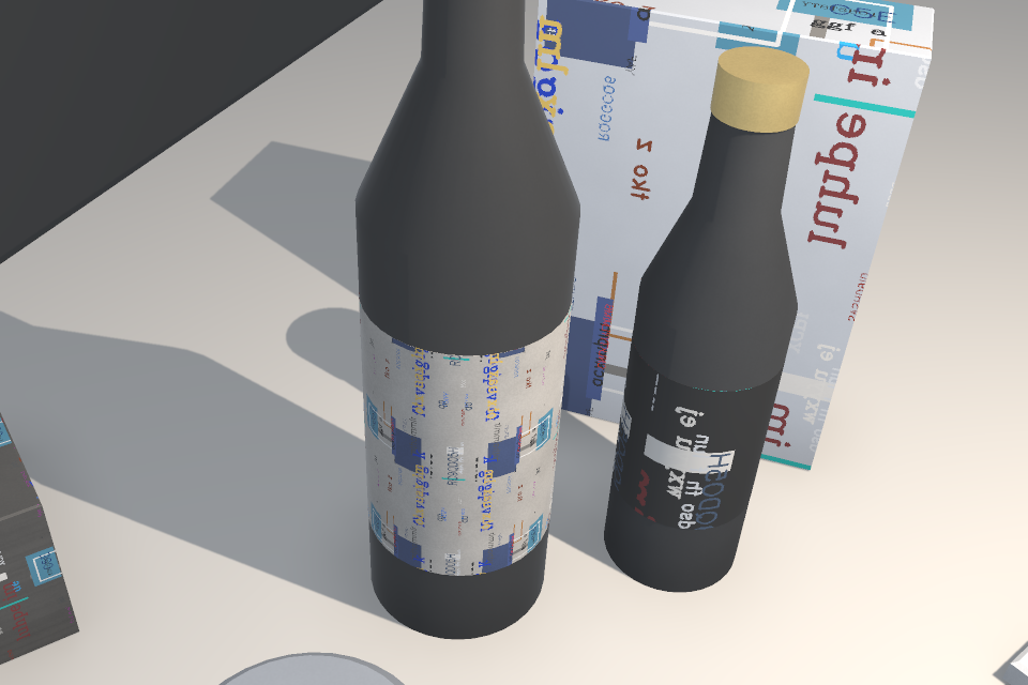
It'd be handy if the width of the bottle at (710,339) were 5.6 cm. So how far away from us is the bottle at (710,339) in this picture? 40.4 cm
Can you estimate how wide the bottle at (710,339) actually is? 5.8 cm
